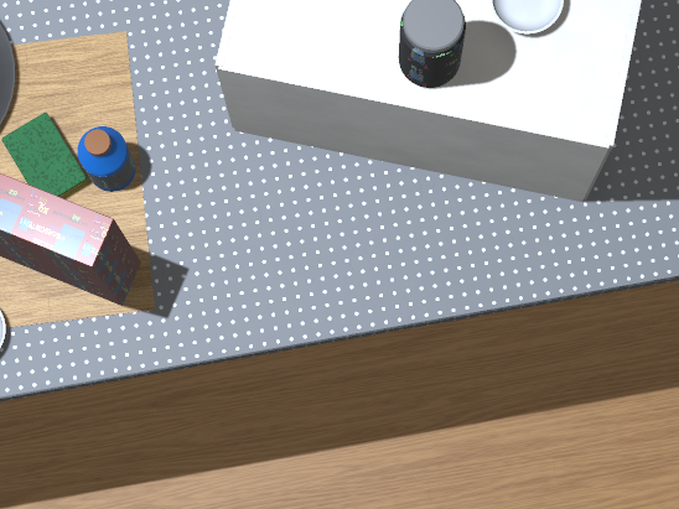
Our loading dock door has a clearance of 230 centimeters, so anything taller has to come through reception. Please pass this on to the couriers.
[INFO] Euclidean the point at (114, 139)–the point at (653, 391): 107 centimeters
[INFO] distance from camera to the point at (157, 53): 251 centimeters
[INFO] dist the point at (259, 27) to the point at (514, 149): 32 centimeters
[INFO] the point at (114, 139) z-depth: 237 centimeters
